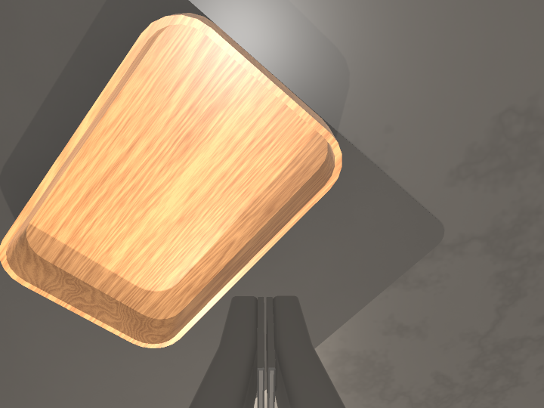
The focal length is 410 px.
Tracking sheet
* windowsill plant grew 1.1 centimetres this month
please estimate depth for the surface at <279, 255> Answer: It's about 23.1 centimetres away.
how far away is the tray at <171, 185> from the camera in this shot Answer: Depth: 20.6 centimetres.
